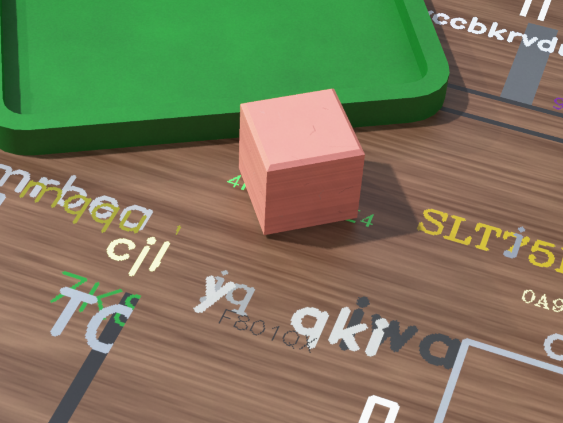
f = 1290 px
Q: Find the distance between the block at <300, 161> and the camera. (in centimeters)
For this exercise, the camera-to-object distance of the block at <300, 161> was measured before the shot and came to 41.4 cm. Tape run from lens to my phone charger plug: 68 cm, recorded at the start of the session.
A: 41.4 cm
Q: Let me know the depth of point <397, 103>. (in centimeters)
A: about 46.8 cm
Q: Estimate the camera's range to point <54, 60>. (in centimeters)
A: about 48.8 cm
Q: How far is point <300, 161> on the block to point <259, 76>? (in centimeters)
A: about 8.1 cm
